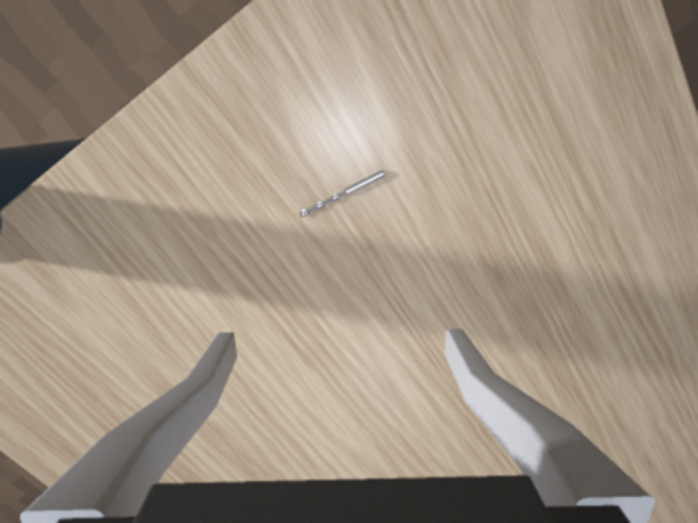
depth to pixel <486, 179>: 334 mm
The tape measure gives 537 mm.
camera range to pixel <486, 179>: 537 mm
